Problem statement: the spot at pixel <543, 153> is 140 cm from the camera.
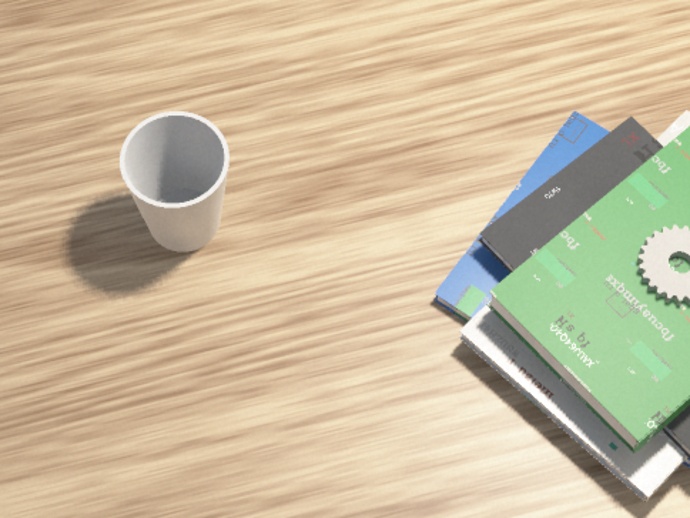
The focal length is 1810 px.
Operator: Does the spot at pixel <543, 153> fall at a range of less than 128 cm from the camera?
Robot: No.
